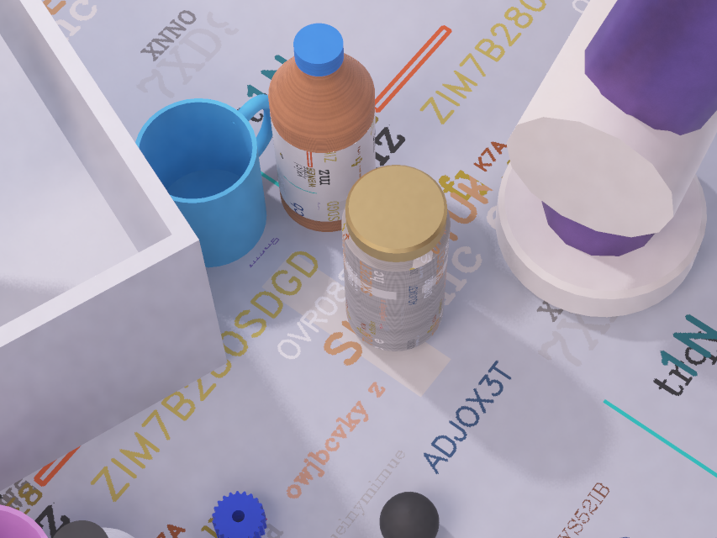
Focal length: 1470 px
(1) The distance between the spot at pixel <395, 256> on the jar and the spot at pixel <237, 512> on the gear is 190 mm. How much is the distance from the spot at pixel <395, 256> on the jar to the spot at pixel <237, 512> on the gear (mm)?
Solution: 190
